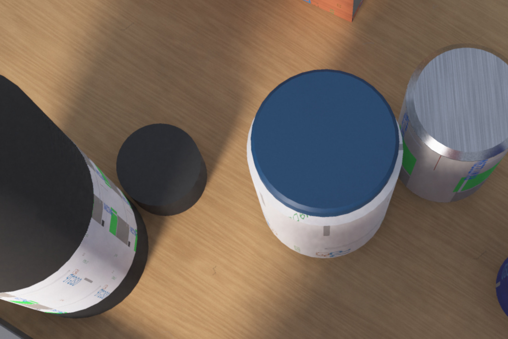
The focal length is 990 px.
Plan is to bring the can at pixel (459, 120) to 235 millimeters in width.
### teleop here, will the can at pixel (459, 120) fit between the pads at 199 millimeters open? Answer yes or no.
yes

